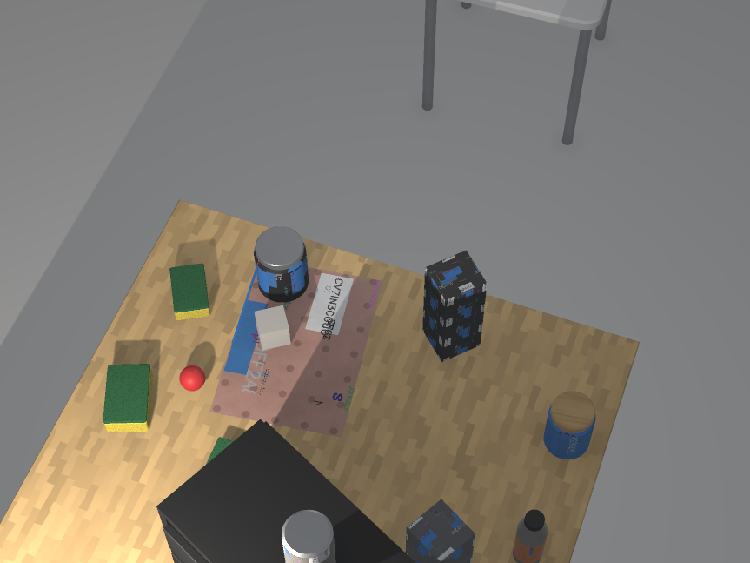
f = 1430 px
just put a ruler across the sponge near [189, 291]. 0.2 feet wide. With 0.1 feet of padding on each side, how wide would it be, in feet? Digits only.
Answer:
0.4
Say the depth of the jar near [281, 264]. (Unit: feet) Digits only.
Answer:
8.1
